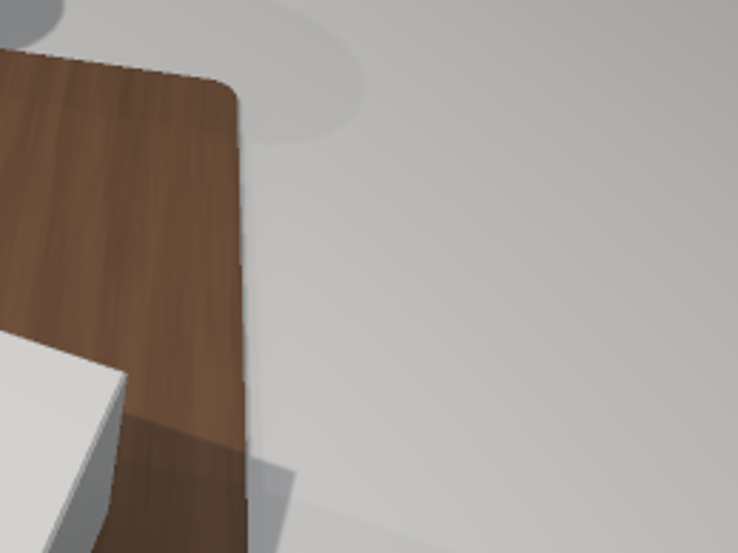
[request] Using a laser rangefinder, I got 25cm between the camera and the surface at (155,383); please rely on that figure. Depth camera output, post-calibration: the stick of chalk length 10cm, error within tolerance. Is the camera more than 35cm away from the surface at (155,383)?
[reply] No.
